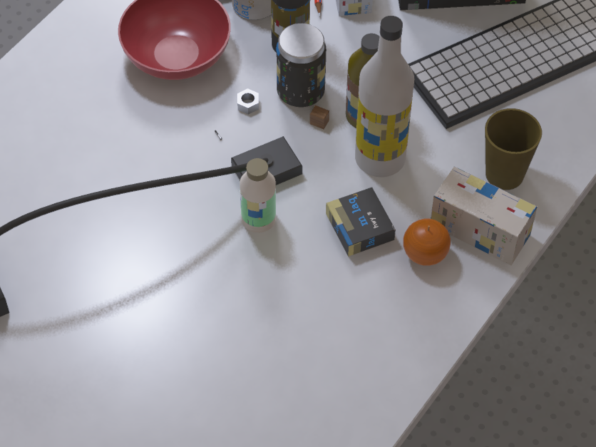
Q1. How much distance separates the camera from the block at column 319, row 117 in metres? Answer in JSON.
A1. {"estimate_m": 2.28}

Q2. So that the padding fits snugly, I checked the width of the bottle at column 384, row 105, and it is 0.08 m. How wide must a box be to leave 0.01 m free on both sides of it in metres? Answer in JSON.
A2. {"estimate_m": 0.1}

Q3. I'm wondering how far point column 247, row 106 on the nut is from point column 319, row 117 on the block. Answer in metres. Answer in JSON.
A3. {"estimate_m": 0.12}

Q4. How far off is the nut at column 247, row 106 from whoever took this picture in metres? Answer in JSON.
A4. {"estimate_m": 2.49}

